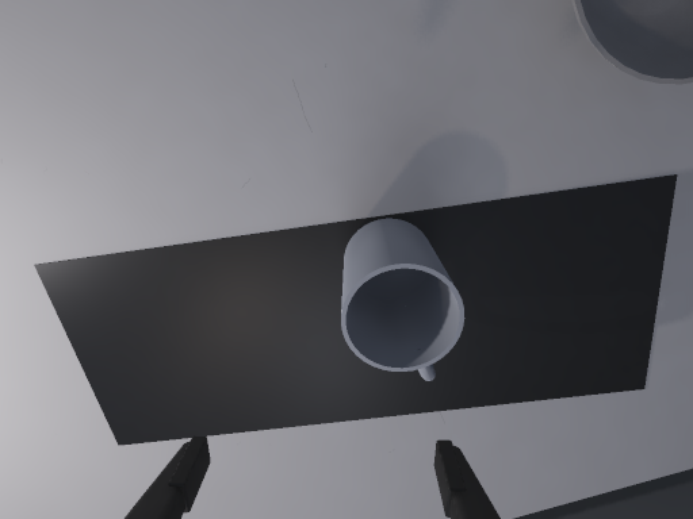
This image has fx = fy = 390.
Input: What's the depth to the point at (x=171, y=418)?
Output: approx. 39.6 centimeters
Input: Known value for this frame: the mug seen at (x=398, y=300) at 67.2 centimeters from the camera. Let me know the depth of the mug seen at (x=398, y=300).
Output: 67.2 centimeters
